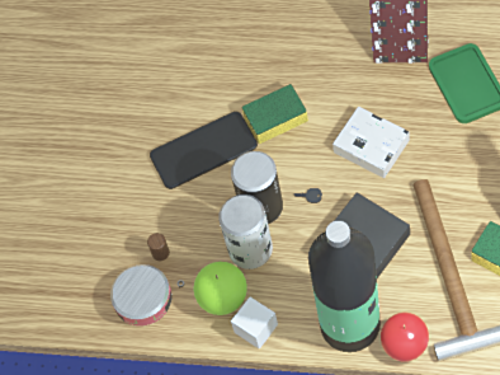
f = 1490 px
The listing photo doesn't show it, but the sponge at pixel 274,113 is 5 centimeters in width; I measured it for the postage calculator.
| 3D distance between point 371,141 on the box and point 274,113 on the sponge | 13 centimeters |
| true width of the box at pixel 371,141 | 8 centimeters |
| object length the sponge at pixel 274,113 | 7 centimeters |
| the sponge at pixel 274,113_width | 5 centimeters |
